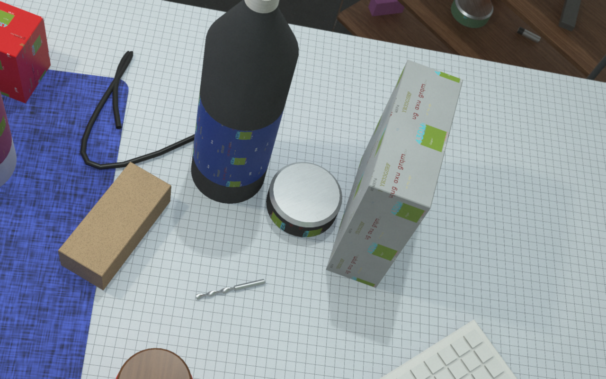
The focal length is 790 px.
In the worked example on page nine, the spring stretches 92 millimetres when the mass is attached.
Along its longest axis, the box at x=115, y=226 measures 133 millimetres.
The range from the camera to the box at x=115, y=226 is 834 millimetres.
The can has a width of 83 millimetres.
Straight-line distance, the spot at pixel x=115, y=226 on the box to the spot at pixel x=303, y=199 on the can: 210 millimetres.
